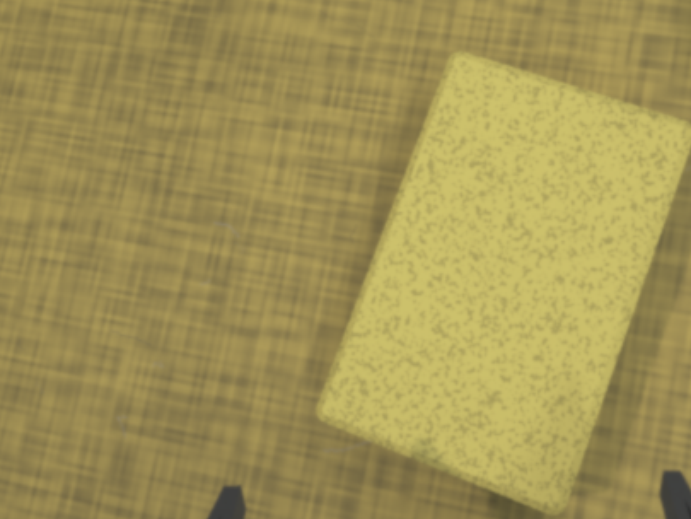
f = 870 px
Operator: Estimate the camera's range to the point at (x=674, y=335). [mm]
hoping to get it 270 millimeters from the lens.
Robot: 209 millimeters
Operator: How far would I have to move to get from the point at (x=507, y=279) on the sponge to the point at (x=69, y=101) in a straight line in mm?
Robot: 142 millimeters
